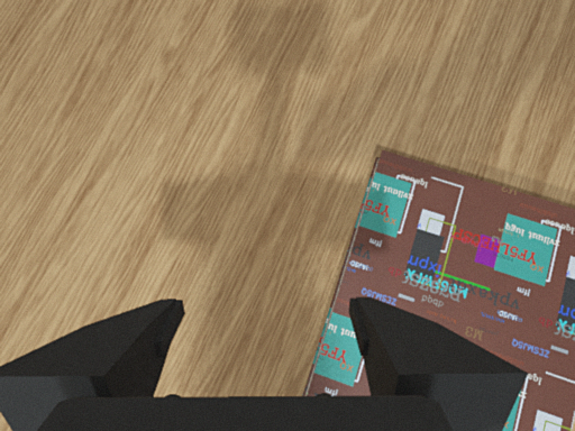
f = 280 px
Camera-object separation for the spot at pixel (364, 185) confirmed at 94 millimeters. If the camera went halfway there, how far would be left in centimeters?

4.7cm.

